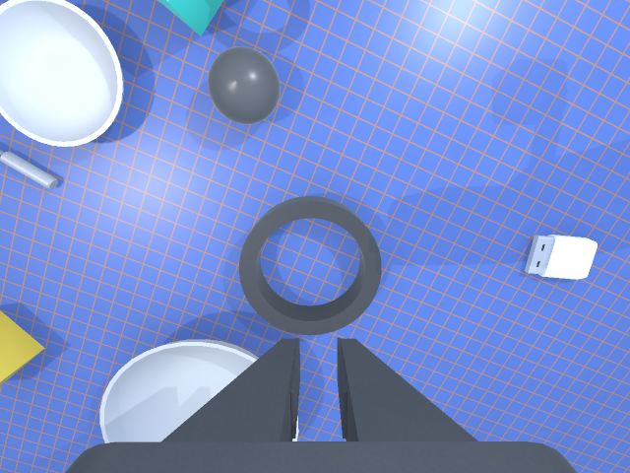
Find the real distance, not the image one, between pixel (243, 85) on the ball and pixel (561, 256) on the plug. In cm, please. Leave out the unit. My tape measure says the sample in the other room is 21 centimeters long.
25.1
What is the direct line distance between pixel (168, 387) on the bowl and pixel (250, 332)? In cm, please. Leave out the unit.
8.4
